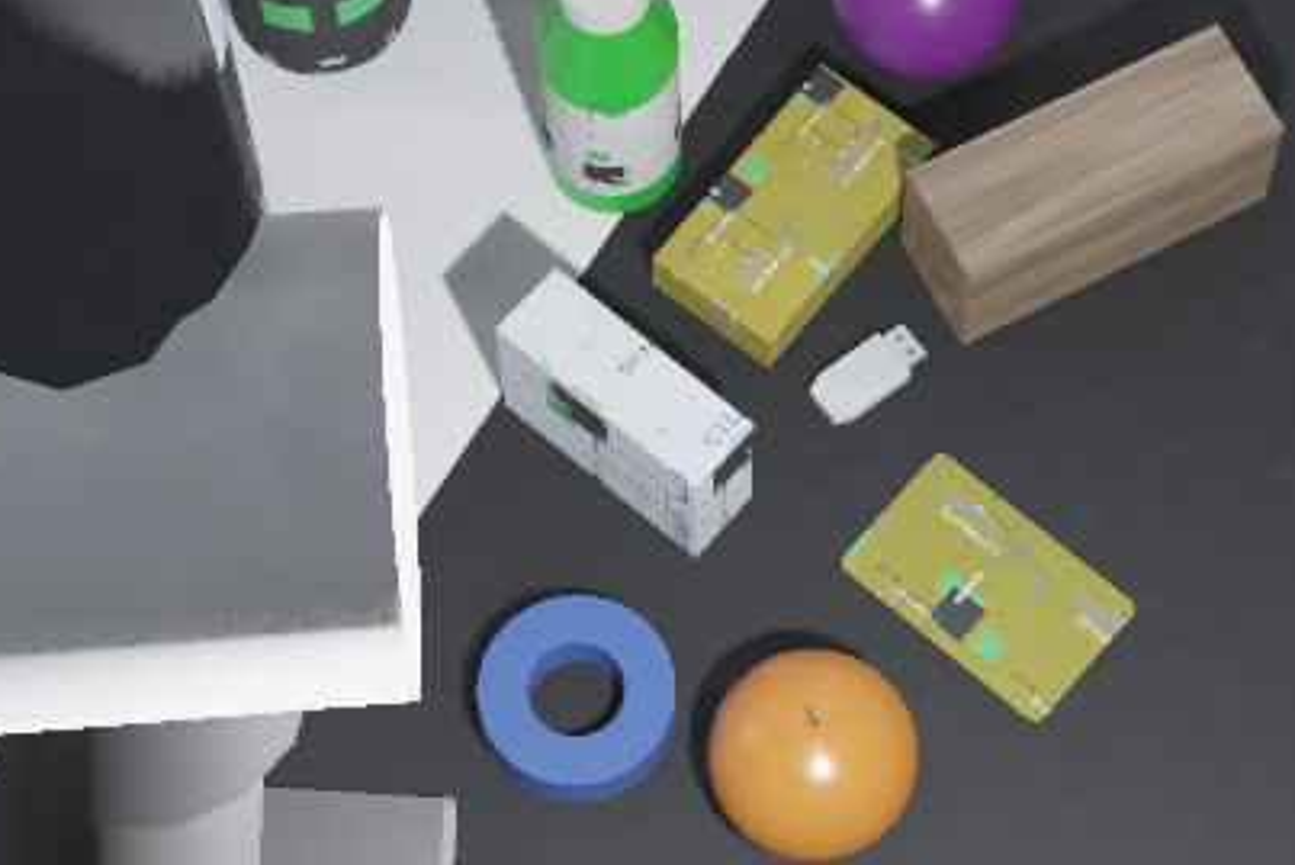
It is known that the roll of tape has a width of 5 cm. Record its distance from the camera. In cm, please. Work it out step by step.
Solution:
Physical size = 5.0 cm (your figure)
Edges: (480, 699), (673, 699)
Apparent size = 673 - 480 = 193 px
Focal length ≈ 4180 px
Distance from the camera = focal length * physical size / apparent size = 4180 * 5.0 / 193 = 108.3 cm
